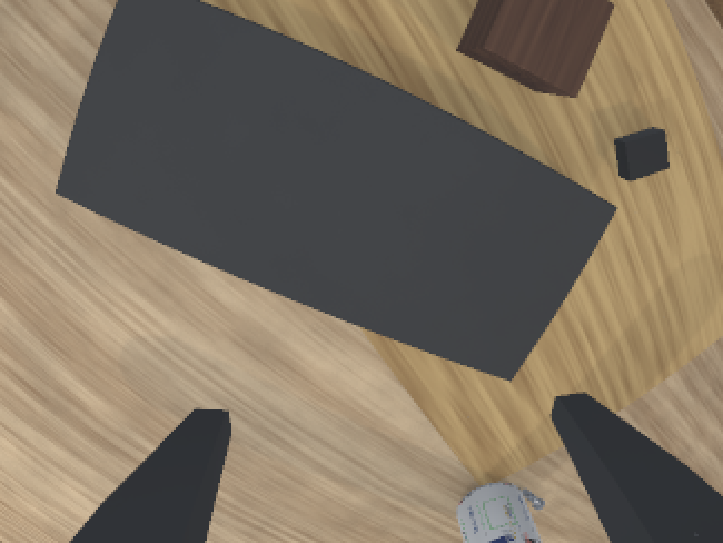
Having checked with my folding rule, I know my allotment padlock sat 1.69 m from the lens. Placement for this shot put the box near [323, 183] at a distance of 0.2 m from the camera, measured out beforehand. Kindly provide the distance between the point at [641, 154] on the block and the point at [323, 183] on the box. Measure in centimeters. About 17.4 centimeters.
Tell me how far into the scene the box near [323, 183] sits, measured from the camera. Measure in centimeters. 20 centimeters.
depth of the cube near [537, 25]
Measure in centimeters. About 17.5 centimeters.
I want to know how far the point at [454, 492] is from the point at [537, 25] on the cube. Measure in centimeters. About 31.3 centimeters.
